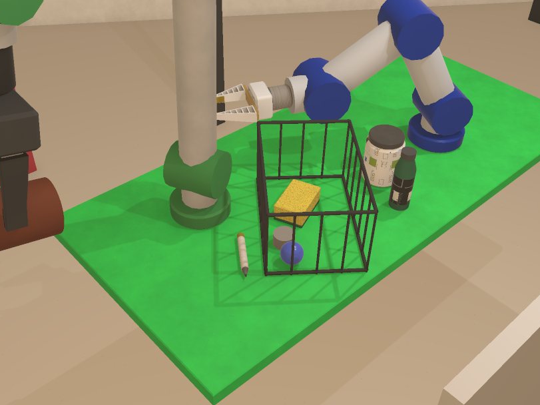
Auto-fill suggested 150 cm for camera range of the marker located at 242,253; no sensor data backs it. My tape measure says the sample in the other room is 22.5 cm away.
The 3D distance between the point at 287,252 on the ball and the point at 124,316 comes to 126.4 cm.
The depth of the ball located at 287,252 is 116 cm.
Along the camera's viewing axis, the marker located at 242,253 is 118.9 cm out.
